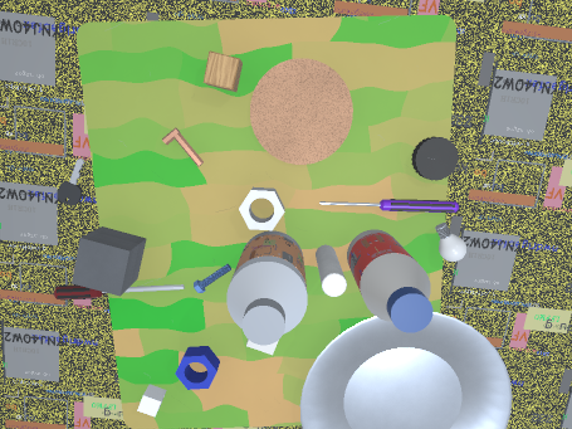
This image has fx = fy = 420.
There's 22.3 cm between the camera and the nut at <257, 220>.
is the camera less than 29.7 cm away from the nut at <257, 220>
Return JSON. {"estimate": true}
